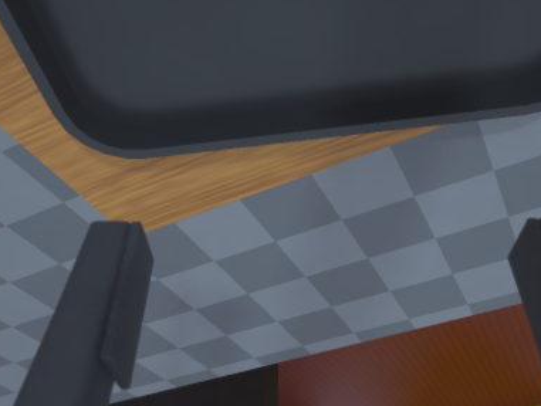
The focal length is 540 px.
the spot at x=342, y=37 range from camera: 0.275 meters.
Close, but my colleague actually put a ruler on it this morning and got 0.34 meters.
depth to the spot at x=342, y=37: 0.34 meters.
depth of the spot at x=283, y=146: 0.417 meters.
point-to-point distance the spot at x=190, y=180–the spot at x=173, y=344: 0.292 meters.
